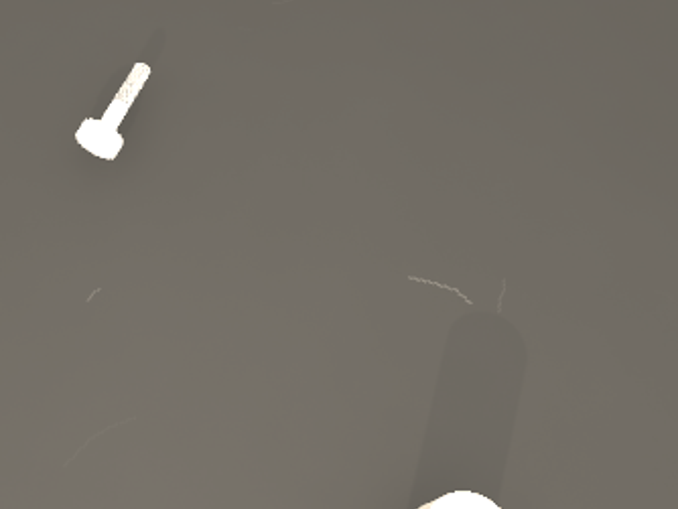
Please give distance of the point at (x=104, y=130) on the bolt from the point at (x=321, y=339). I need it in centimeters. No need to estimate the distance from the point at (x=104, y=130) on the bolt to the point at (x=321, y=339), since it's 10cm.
10cm
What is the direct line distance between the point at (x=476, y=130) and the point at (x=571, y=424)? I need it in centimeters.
~10.2cm
